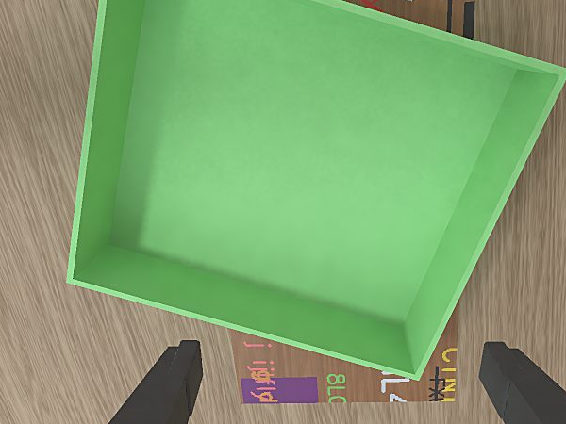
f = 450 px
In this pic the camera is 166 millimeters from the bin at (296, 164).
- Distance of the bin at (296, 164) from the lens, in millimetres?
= 166
